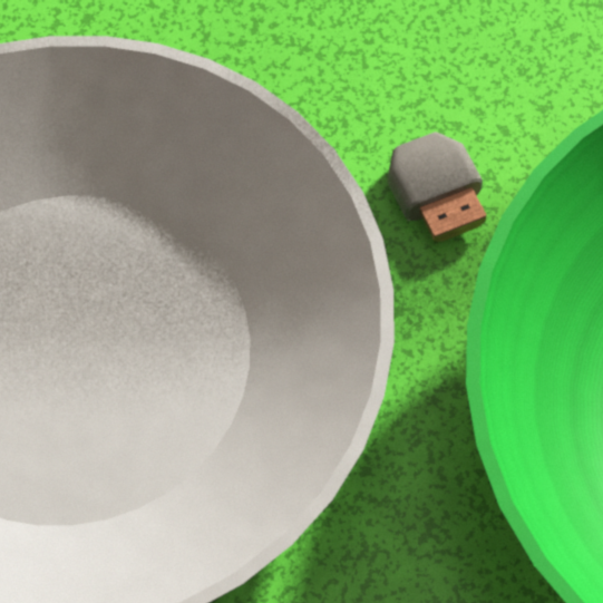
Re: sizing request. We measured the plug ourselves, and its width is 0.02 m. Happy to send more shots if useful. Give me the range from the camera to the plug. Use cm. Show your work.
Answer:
Real size = 2.0 cm, as given
Opposite edges: (399, 206), (475, 168)
Size in the image = sqrt((475 - 399)^2 + (206 - 168)^2) = 85 px
Focal length: about 1790 px
Depth = focal length * real size / size in the image = 1790 * 2.0 / 85 = 42.1 cm
